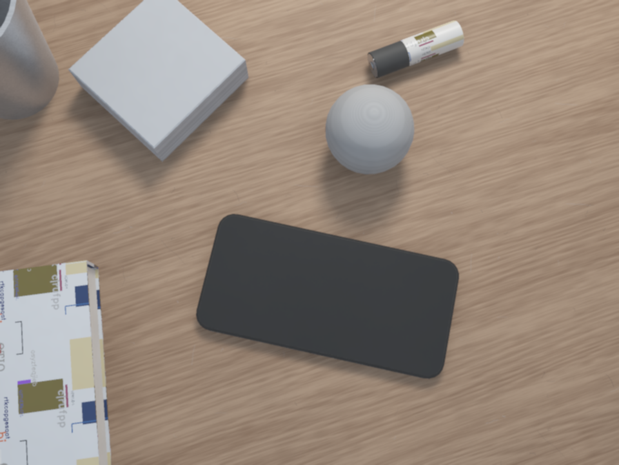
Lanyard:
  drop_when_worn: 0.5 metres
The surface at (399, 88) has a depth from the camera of 0.46 metres.
